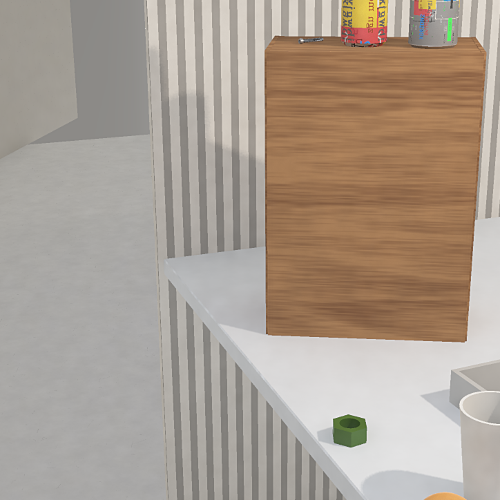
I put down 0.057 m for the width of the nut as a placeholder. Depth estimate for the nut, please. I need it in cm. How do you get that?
True size: about 3.9 cm
Opposite edges: (333, 430), (366, 430)
Size in the image = 366 - 333 = 33 px
Focal length: about 1020 px
Distance = focal length * true size / size in the image = 1020 * 3.9 / 33 = 120.5 cm
